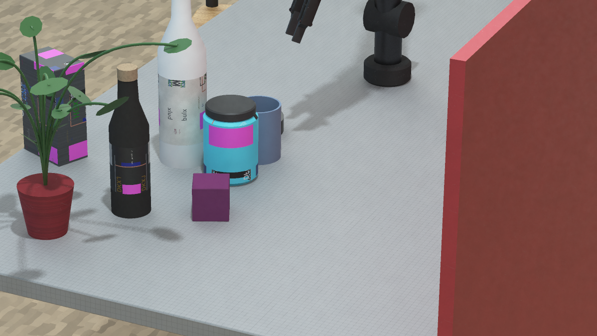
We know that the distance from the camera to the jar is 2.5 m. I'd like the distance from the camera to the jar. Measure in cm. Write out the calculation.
Distance = 250.0 cm (given)
No estimate is needed, so the answer is 250.0 cm.
